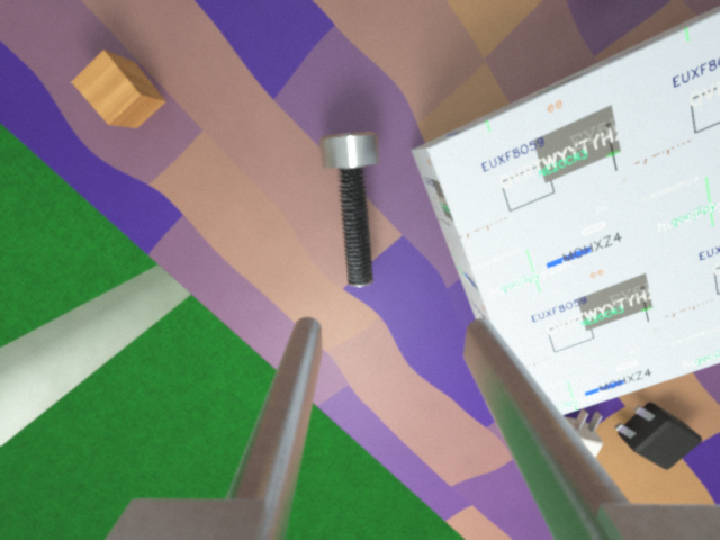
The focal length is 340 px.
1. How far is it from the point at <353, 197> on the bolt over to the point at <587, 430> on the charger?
Close to 11.3 in.
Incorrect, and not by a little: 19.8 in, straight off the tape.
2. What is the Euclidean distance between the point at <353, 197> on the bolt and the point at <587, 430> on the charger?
No need to estimate: it's 19.8 in.
